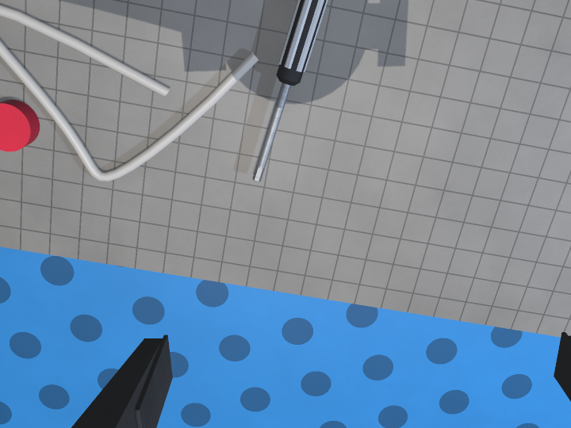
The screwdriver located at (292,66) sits 35 centimeters from the camera.
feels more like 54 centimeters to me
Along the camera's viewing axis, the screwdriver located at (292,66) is 35 centimeters out.
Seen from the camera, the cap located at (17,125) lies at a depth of 36 centimeters.
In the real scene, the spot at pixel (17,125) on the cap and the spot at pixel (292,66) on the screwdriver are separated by 18 centimeters, point to point.
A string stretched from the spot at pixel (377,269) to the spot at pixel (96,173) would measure 21 centimeters.
